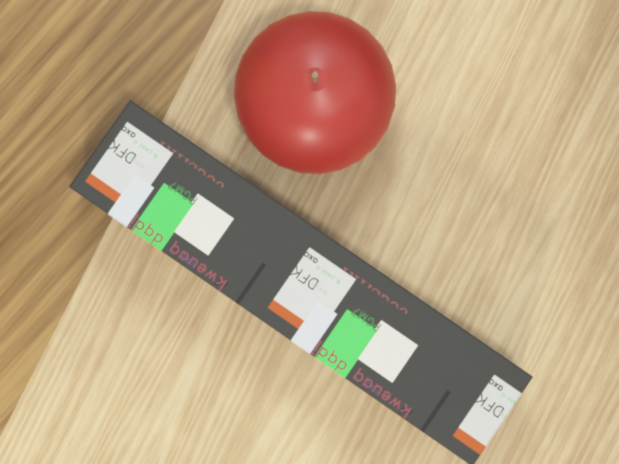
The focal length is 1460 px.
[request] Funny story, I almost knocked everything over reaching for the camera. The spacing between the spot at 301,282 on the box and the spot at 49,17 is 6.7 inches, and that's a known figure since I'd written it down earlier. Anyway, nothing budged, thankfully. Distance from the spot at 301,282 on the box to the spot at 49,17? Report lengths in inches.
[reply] 6.7 inches
